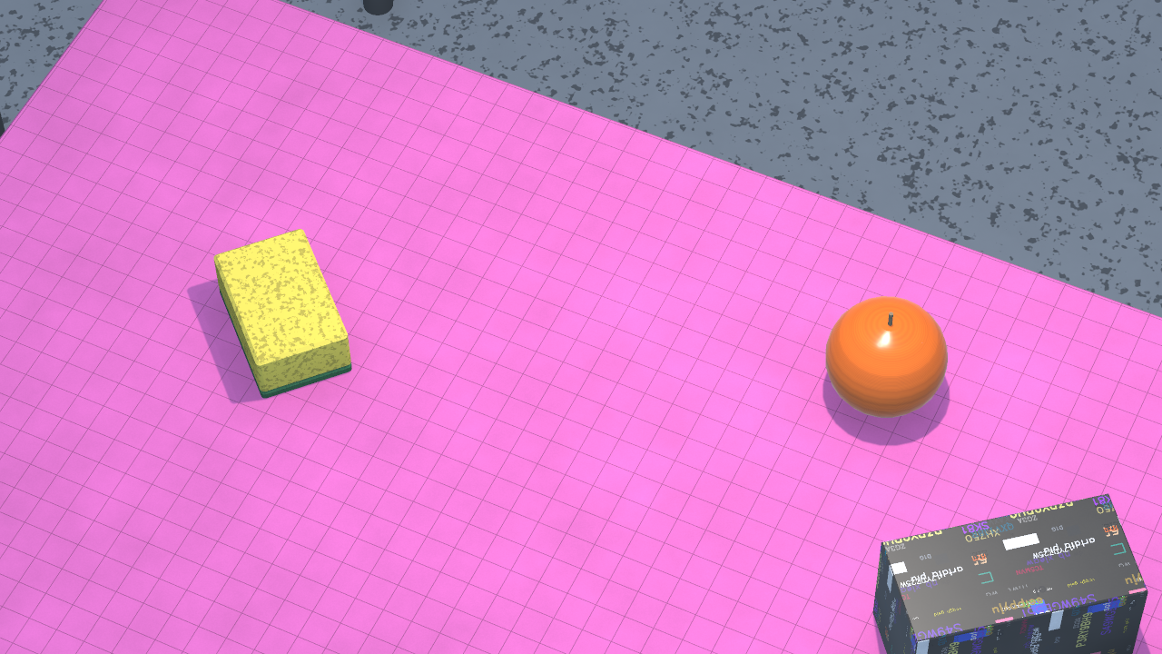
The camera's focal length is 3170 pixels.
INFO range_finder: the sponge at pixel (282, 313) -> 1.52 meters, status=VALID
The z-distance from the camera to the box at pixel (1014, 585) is 1.39 meters.
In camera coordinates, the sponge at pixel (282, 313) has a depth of 1.52 meters.
